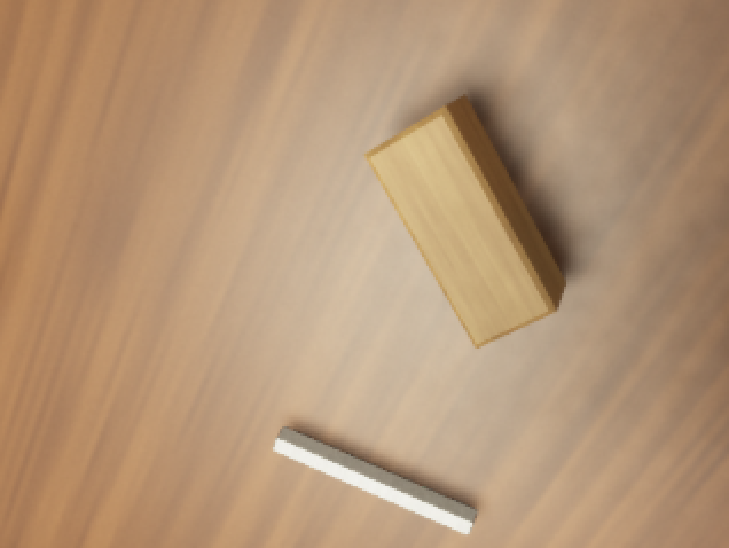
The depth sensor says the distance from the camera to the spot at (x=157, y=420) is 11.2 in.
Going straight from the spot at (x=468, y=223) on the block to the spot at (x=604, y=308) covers 1.9 in.
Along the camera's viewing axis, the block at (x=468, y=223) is 8.2 in out.
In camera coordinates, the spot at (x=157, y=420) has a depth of 11.2 in.
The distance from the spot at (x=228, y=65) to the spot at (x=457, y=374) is 4 in.
